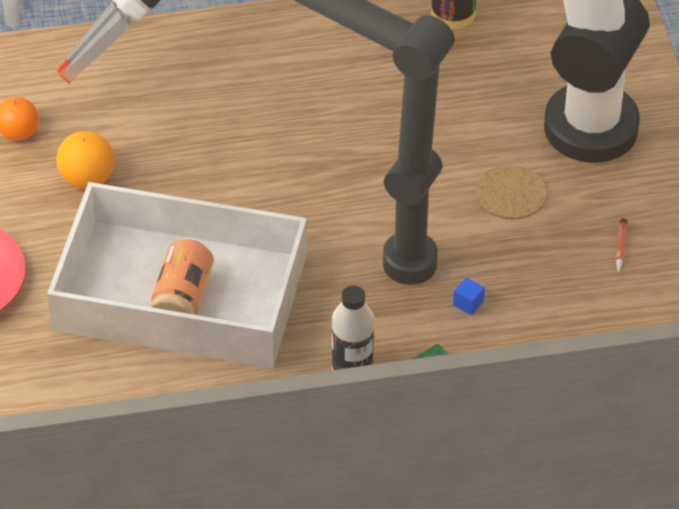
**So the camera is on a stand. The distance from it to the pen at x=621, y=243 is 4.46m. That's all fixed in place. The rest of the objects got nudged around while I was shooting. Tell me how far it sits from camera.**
4.46m.

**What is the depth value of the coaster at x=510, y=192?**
4.54m.

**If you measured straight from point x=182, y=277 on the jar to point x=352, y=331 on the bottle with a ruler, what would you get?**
0.31m.

